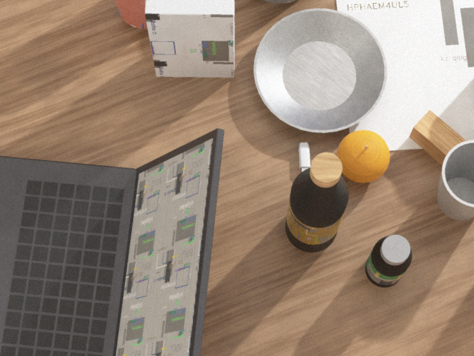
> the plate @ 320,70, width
I'd estimate 6 inches.
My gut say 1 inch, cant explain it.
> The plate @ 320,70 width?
Around 6 inches, I'd say.
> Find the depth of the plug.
Close to 51 inches.
